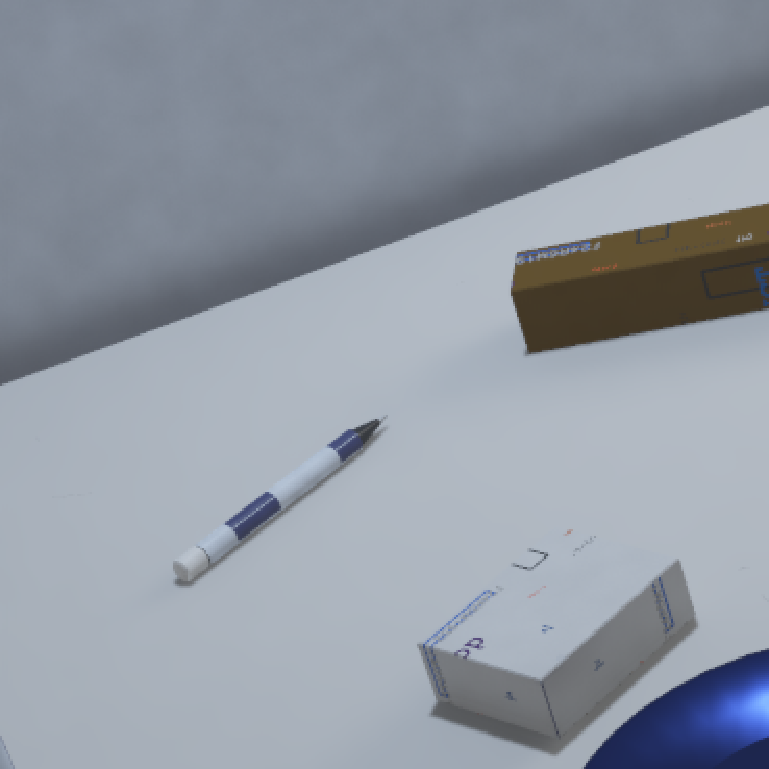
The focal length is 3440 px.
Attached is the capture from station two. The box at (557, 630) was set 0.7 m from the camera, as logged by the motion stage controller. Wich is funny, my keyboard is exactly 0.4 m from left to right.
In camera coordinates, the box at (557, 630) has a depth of 0.7 m.
